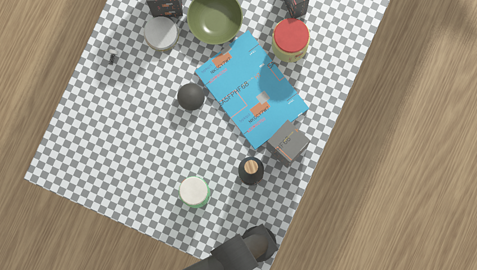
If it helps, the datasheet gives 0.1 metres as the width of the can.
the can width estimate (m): 0.1
